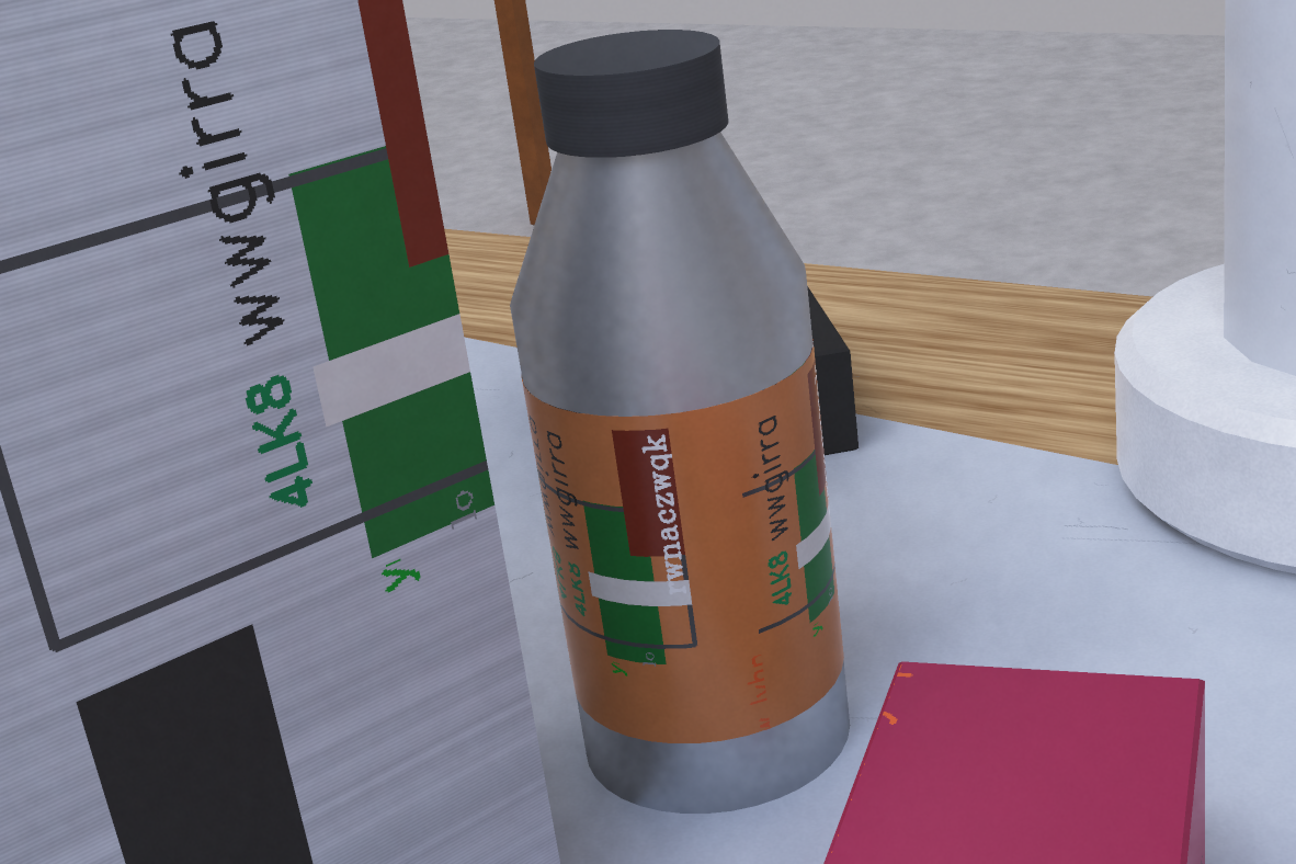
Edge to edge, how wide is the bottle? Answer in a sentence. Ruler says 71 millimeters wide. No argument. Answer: Edge to edge, the bottle spans 71 millimeters.
